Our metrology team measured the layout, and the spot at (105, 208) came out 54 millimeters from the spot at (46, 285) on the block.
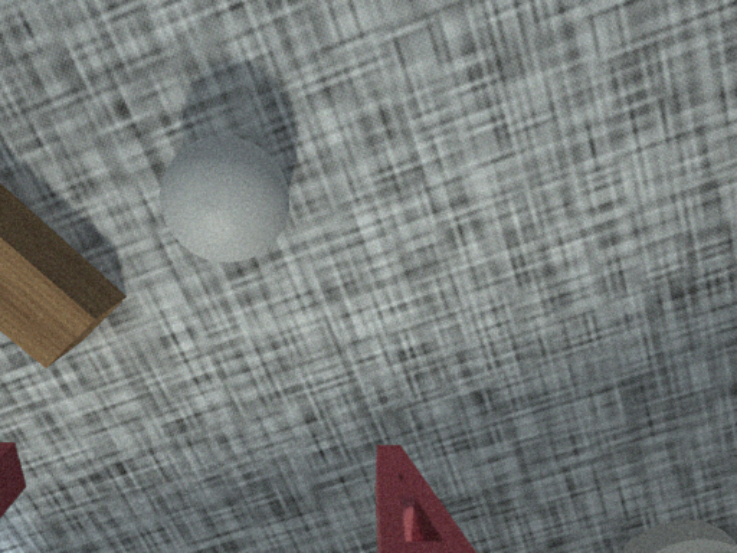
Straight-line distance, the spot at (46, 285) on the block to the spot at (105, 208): 54 millimeters.
